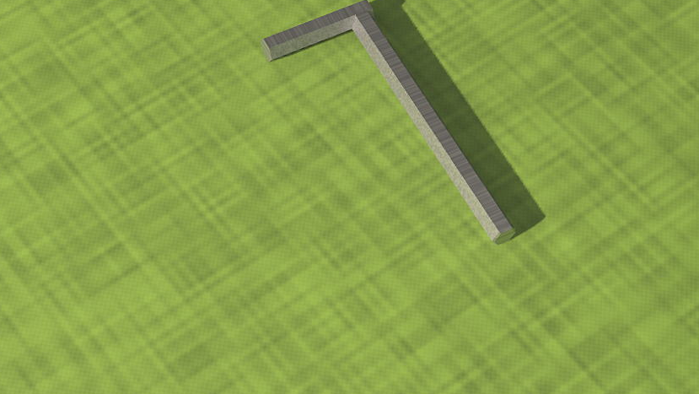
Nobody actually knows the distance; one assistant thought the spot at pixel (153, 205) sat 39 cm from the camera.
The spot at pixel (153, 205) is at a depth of 42 cm.
